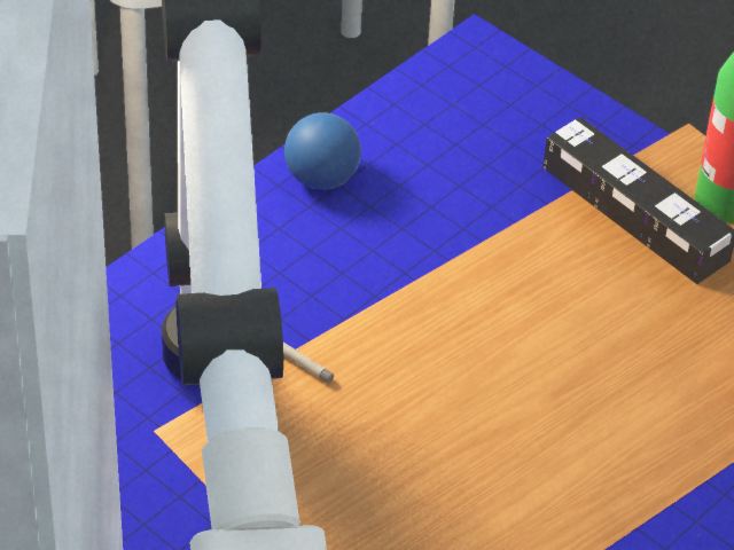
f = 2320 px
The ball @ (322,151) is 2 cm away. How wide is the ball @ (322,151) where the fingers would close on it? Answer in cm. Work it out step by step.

2 cm can't be right, so I'll go by the picture.
Distance ≈ 199.7 cm
Opposite edges: (288, 134), (356, 167)
Apparent size = √((356 − 288)² + (167 − 134)²) = 76 px
True size = distance × apparent size ÷ focal length = 199.7 × 76 ÷ 2320 = 6.5 cm
